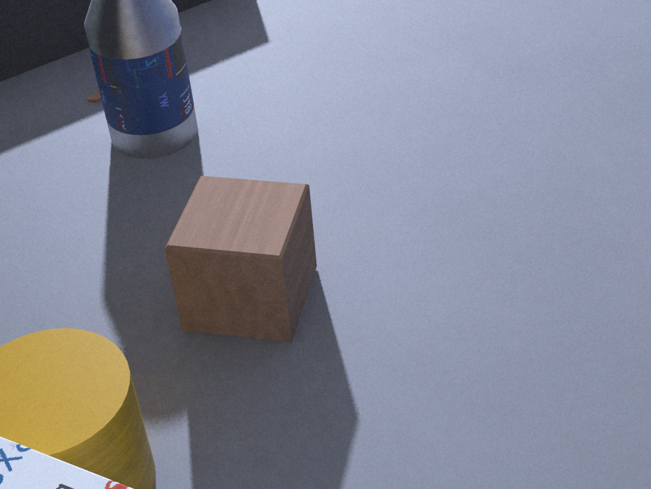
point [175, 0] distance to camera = 26.5 inches.
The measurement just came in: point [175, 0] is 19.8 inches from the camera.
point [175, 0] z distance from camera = 19.8 inches.
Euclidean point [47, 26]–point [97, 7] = 3.7 inches.
